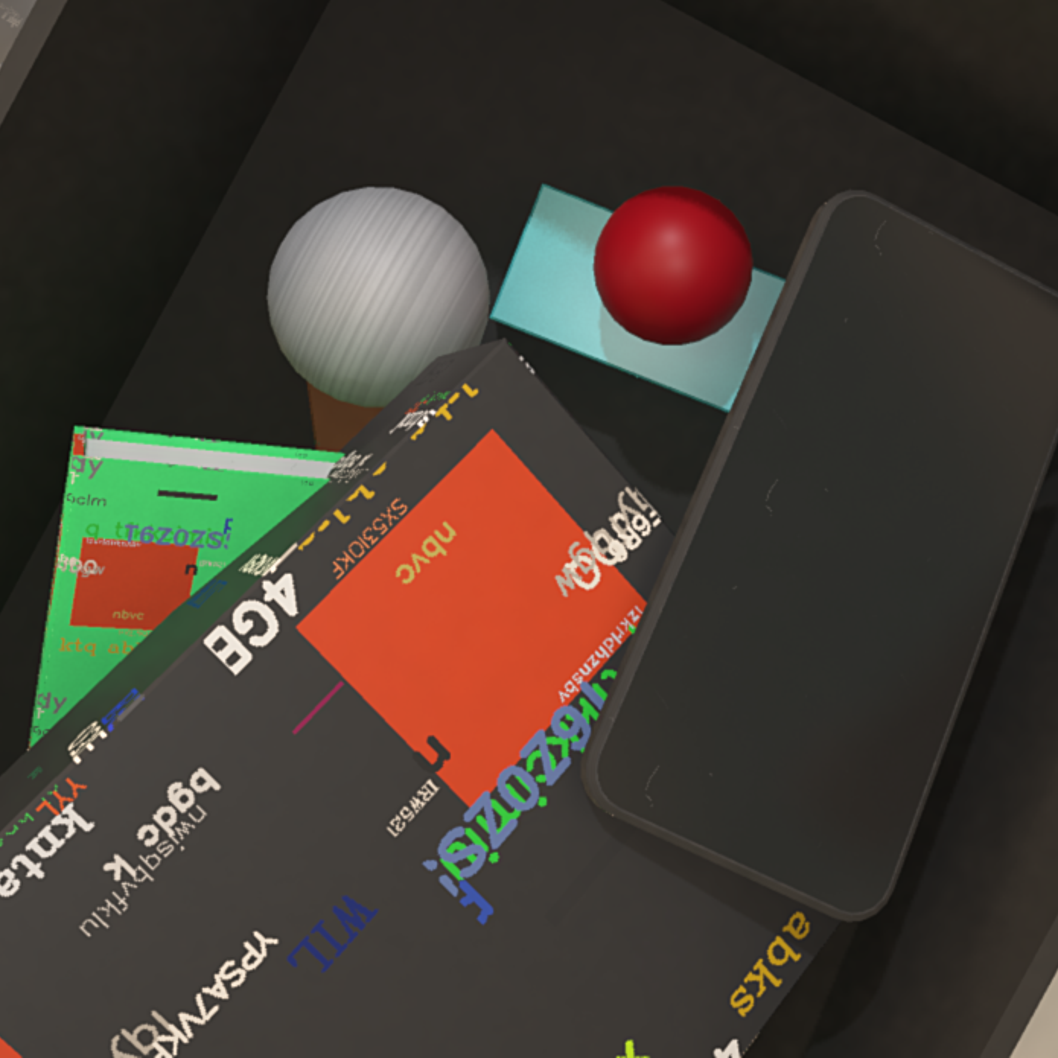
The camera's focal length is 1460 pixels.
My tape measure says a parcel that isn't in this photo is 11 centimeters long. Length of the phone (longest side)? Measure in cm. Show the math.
Distance ~ 30.8 cm
Opposite edges: (719, 863), (982, 252)
Size in pixels = sqrt((982 - 719)**2 + (863 - 252)**2) = 665 px
Physical size = distance * size in pixels / focal length = 30.8 * 665 / 1460 = 14.0 cm
